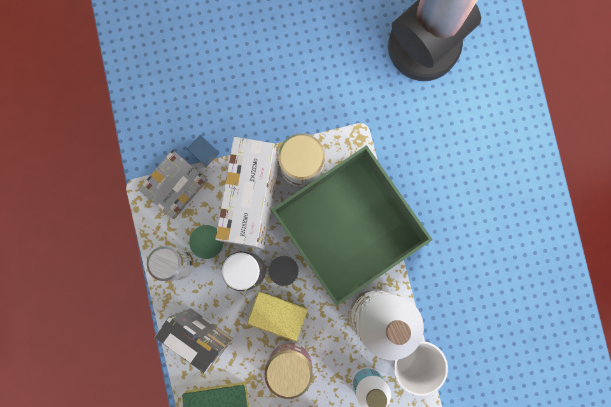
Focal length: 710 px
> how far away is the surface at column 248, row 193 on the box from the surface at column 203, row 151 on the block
20.3 cm
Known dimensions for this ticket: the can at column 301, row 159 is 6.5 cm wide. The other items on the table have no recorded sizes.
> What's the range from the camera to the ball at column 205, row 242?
106.6 cm
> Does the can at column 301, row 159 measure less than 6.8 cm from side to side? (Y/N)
Y
